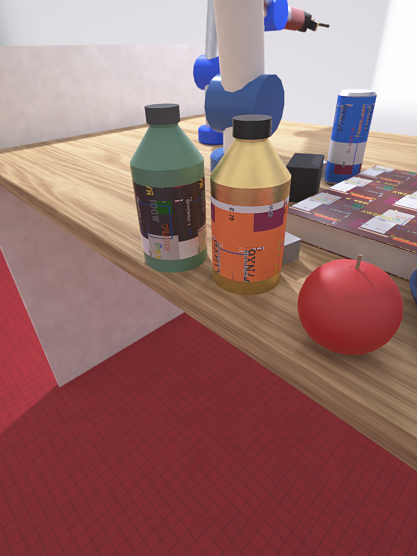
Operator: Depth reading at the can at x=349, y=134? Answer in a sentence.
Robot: In camera coordinates, the can at x=349, y=134 has a depth of 495 mm.
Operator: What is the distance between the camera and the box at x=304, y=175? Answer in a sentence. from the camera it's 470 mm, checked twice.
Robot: The distance from the camera to the box at x=304, y=175 is 470 mm.
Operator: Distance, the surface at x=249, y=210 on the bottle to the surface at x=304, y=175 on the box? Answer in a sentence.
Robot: The distance from the surface at x=249, y=210 on the bottle to the surface at x=304, y=175 on the box is 247 mm.
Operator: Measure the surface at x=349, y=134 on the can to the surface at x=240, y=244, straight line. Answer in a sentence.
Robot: The vector from the surface at x=349, y=134 on the can to the surface at x=240, y=244 has a length of 337 mm.
